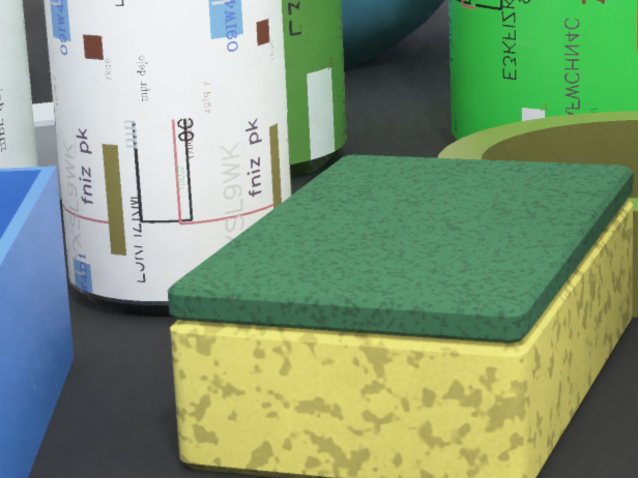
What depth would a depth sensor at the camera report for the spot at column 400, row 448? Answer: roughly 33.4 cm
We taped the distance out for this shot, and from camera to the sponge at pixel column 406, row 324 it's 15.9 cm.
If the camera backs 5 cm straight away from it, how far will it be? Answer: 20.9 cm
